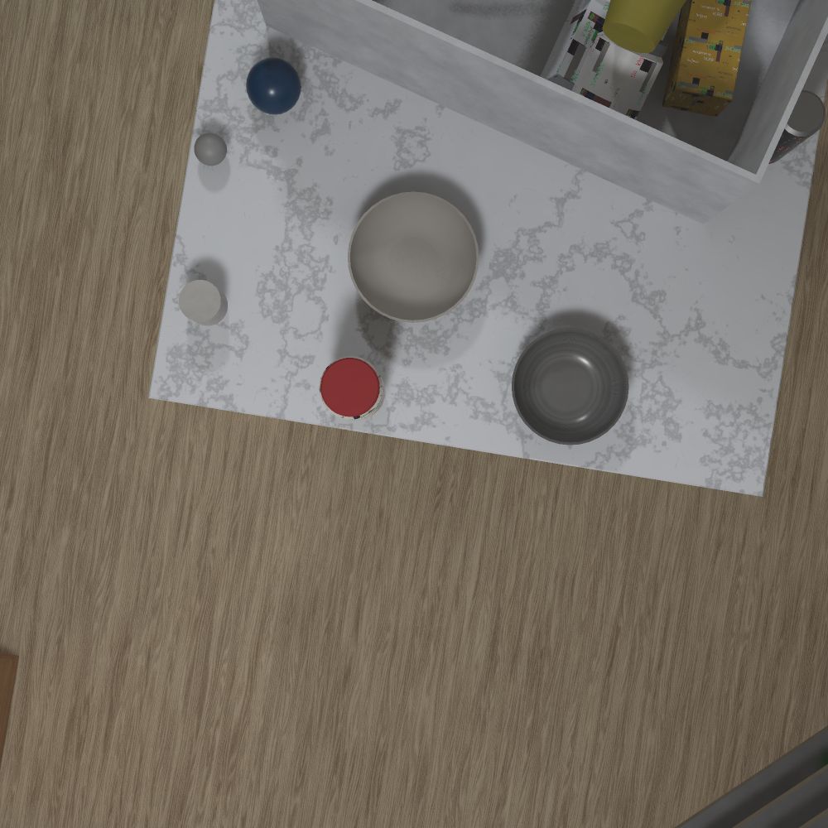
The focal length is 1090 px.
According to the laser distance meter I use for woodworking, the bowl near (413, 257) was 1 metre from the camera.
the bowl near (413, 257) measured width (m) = 0.1
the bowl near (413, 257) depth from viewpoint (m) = 1
